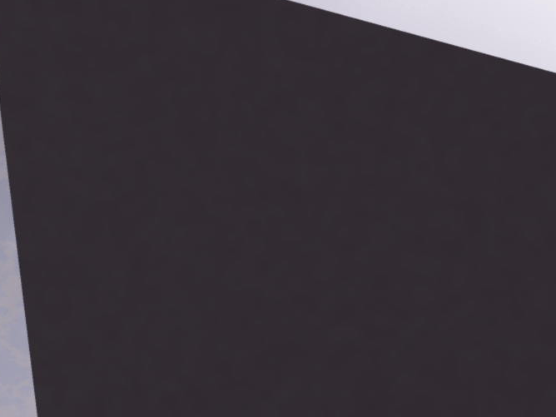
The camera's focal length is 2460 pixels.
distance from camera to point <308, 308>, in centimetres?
Point <308, 308> sits 82.7 cm from the camera.
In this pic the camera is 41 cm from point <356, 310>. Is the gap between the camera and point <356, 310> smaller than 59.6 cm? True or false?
True
